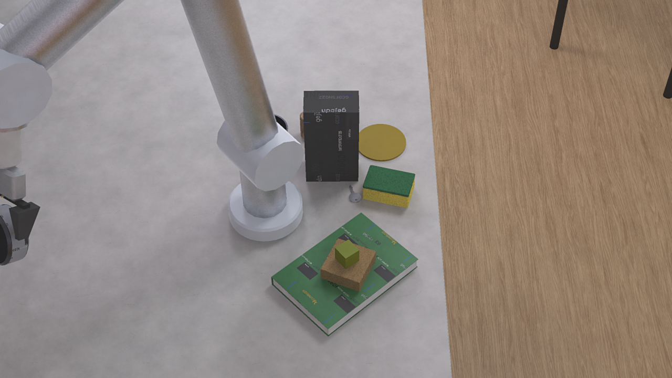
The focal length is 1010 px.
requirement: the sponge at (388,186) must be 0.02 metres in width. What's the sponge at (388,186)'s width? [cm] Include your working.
Depth ≈ 186.8 cm
Edges: (364, 181), (412, 191)
Span in pixels = √((412 - 364)² + (191 - 181)²) = 49 px
Physical span = depth · span in pixels / focal length = 186.8 · 49 / 1010 = 9.1 cm
